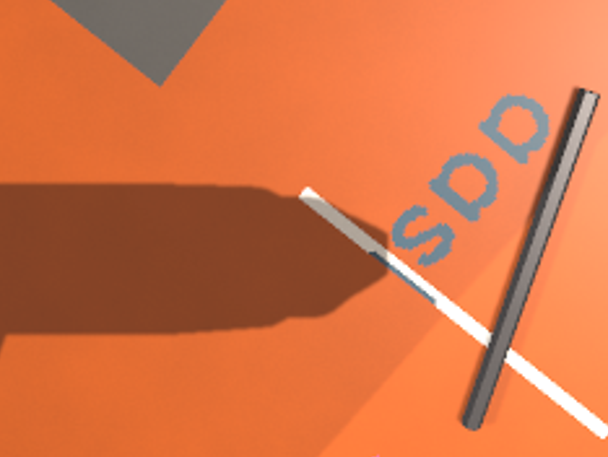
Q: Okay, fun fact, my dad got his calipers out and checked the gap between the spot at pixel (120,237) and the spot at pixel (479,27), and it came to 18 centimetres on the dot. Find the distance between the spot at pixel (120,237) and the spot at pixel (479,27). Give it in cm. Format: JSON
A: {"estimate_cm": 18}
